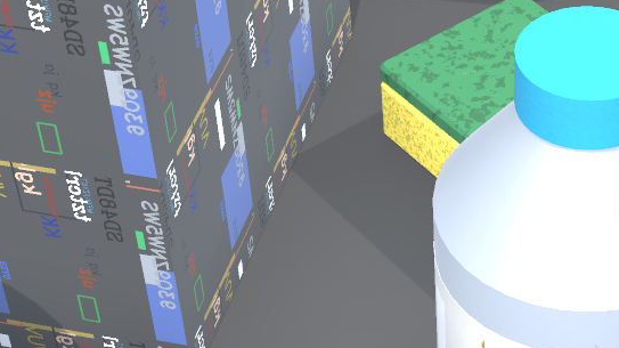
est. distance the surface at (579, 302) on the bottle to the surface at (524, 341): 0.7 inches.
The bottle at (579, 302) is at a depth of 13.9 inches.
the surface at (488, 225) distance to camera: 14.2 inches.
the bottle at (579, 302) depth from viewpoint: 13.9 inches.
